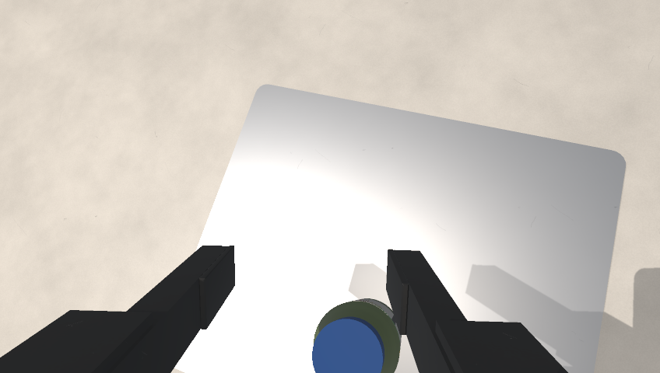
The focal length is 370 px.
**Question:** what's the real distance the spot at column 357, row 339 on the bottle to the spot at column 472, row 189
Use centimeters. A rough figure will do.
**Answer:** That's roughly 14 cm.

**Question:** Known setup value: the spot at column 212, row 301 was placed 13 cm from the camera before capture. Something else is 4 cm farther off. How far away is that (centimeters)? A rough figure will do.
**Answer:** That comes to 17 cm.

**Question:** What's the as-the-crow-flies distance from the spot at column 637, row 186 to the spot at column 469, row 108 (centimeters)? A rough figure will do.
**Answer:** I get 11 cm.

